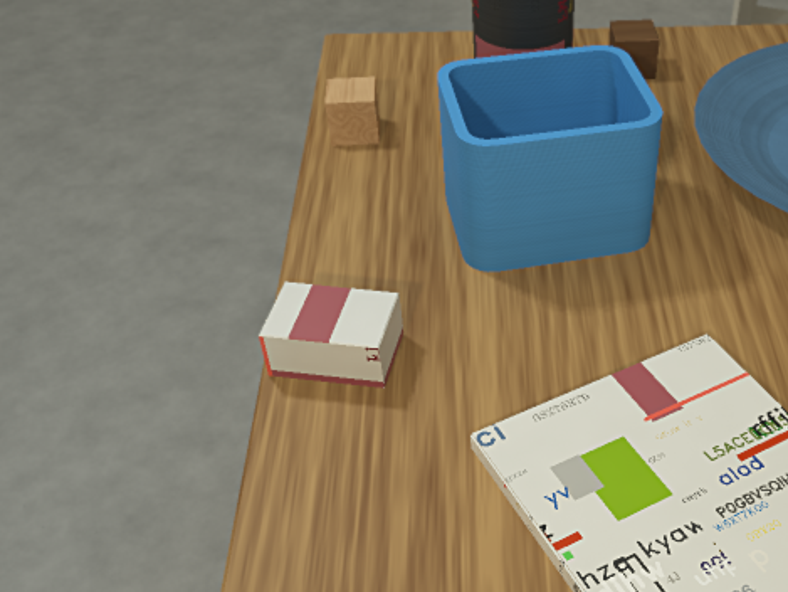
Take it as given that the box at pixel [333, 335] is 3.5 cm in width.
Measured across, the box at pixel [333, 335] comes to 3.5 cm.
